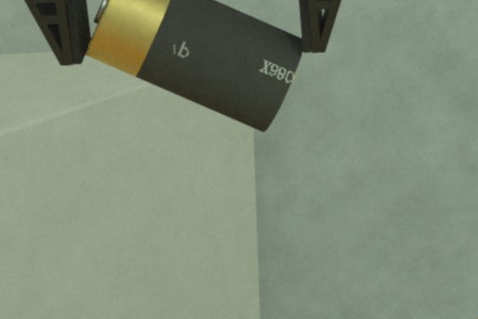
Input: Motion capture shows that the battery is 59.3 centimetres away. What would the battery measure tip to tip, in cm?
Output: 6.2 centimetres.
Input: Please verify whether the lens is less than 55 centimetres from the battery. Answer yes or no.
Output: No.
